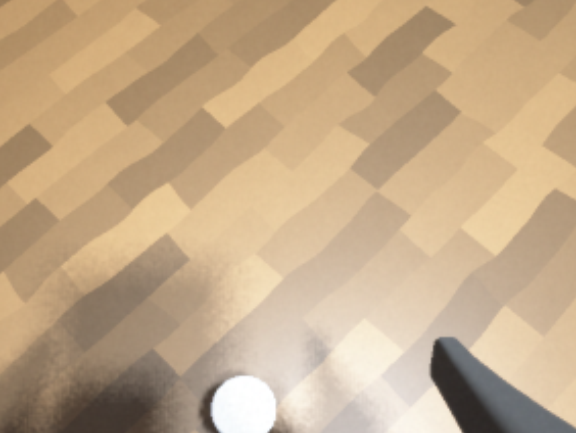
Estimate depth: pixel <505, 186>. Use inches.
12.4 inches
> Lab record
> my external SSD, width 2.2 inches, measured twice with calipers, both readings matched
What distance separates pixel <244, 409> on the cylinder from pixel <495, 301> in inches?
6.1 inches
